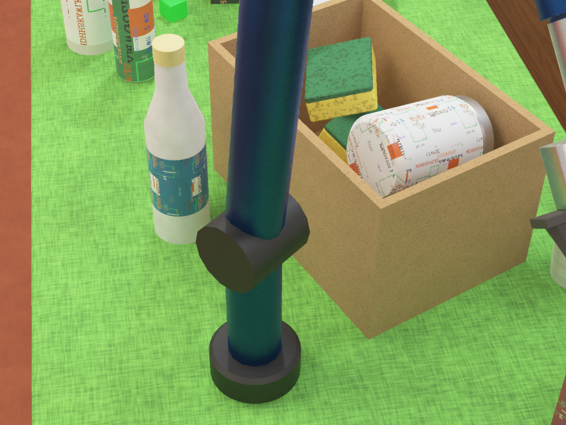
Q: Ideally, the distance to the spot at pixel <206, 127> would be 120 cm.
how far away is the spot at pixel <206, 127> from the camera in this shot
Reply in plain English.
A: It's roughly 125.9 cm from the lens.
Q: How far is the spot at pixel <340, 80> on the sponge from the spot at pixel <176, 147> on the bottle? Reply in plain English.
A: About 18.4 cm, straight-line.
